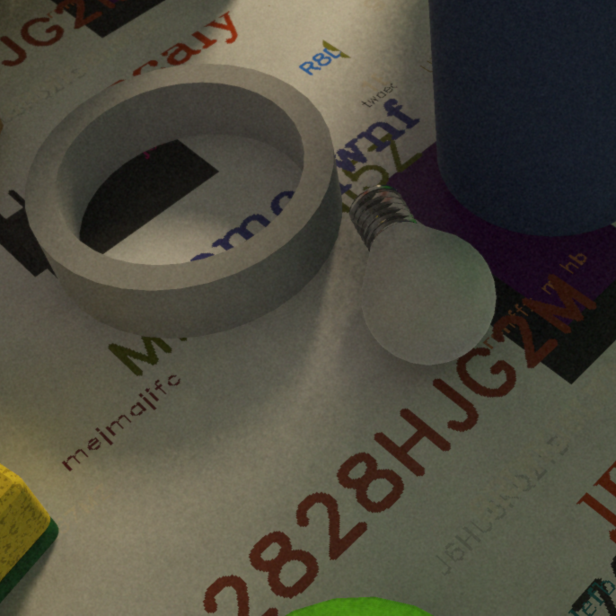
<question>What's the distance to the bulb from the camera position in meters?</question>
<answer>0.281 m.</answer>
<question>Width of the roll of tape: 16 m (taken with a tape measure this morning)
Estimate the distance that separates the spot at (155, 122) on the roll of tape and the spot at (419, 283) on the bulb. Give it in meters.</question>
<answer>0.131 m.</answer>
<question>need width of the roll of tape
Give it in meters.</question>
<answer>16 m can't be right. It looks like about 0.091 m.</answer>
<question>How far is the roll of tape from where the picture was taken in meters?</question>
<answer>0.358 m.</answer>
